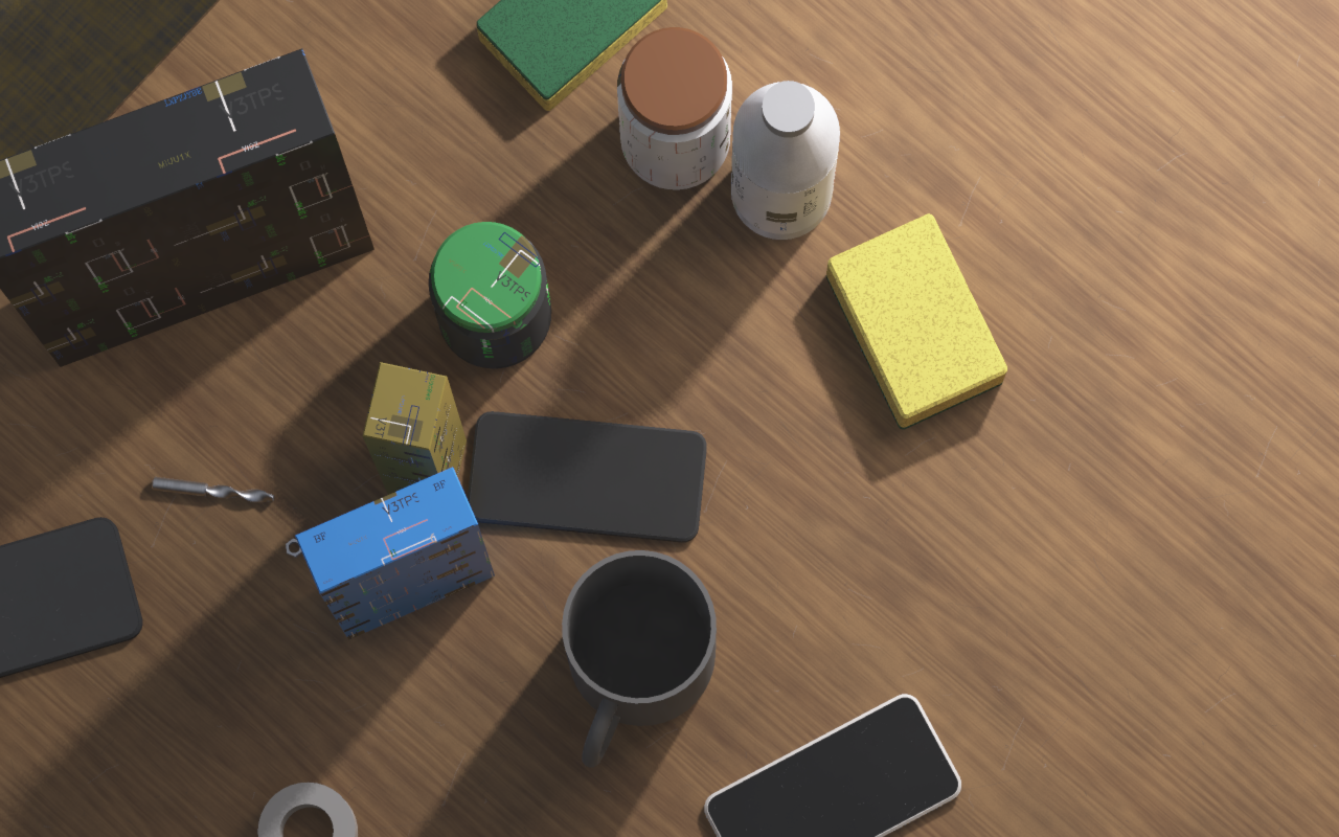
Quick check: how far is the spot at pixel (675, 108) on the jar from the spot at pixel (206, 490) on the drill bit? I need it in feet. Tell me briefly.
It's about 1.2 feet.
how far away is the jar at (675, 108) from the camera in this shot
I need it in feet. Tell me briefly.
It's 7.7 feet away.
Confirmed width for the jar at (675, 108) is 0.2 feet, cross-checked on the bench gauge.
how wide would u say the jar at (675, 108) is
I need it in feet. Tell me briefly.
0.2 feet
